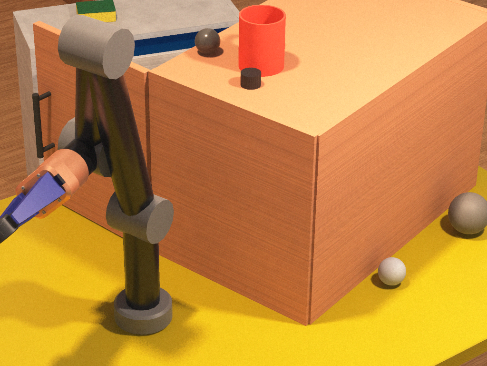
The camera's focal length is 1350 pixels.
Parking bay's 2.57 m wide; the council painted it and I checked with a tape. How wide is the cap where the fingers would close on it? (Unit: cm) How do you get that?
Distance ≈ 199.1 cm
Opposite edges: (240, 78), (260, 78)
Size in the image = 260 − 240 = 20 px
True size = distance × size in the image ÷ focal length = 199.1 × 20 ÷ 1350 = 2.9 cm
